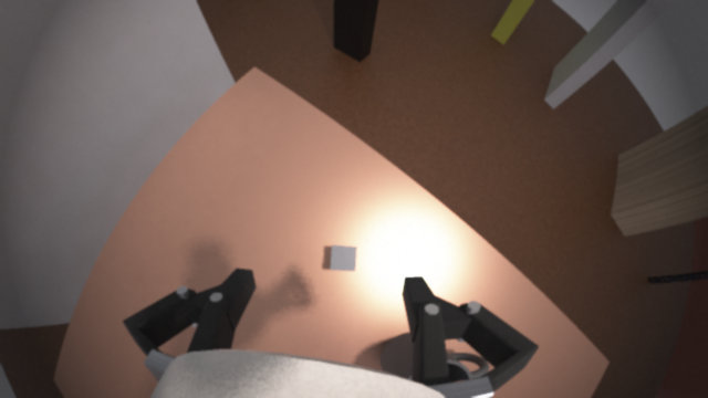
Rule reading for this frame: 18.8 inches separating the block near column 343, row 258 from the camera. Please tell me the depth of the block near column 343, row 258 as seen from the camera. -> The camera is separated from the block near column 343, row 258 by 18.8 inches.
